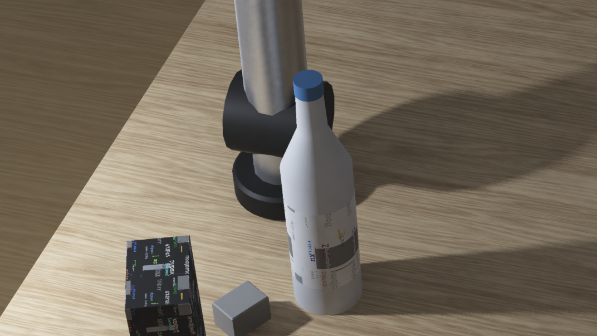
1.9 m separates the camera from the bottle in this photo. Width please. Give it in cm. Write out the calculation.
Depth = 190.0 cm, as given
Opposite edges: (283, 196), (354, 188)
Apparent size = sqrt((354 - 283)**2 + (196 - 188)**2) = 71 px
Focal length ~ 1820 px
Physical size = depth * apparent size / focal length = 190.0 * 71 / 1820 = 7.4 cm
